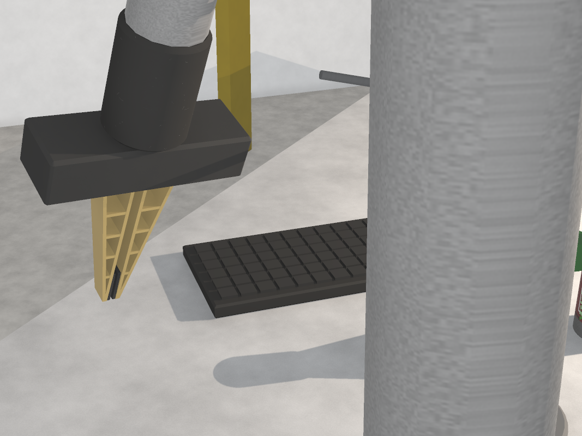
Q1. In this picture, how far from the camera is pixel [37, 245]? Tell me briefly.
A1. It's roughly 235.4 centimeters from the lens.

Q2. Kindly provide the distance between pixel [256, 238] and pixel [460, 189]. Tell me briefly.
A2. My estimate is 77.4 centimeters.

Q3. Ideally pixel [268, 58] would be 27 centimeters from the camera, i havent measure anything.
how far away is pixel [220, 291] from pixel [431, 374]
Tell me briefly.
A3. 66.1 centimeters

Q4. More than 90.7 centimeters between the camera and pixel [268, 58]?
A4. yes

